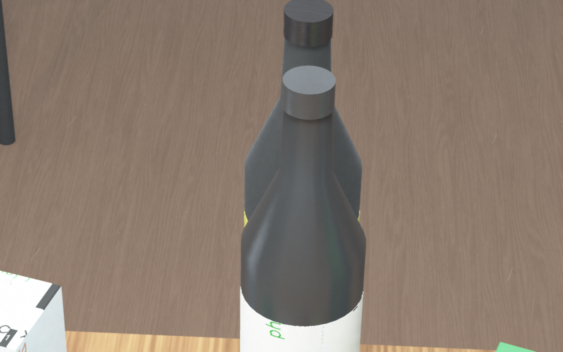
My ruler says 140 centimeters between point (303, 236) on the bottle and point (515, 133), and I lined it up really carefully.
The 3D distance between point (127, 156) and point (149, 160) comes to 3.1 centimeters.
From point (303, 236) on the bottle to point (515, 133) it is 140 centimeters.
